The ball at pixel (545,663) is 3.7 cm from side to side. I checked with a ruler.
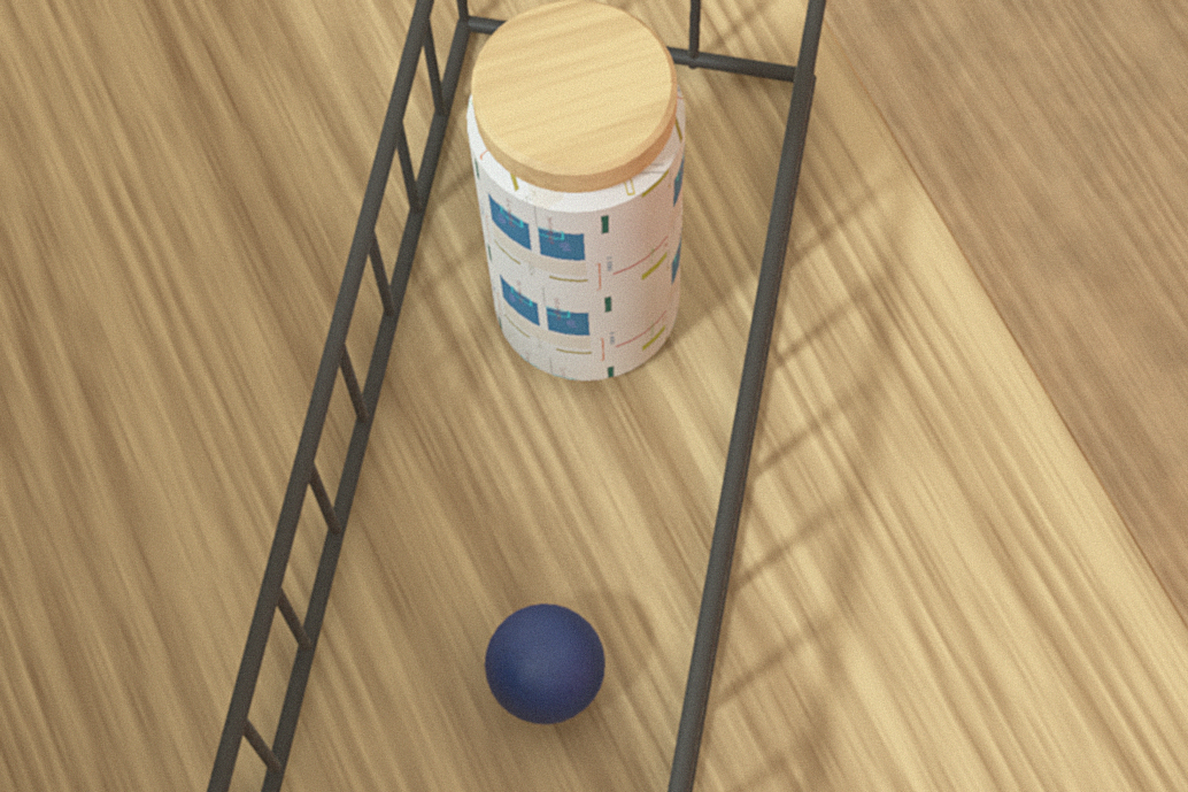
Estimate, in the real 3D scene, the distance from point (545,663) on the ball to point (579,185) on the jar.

approximately 14.6 cm

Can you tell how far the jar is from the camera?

approximately 56 cm

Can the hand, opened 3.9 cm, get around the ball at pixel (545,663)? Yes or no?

yes

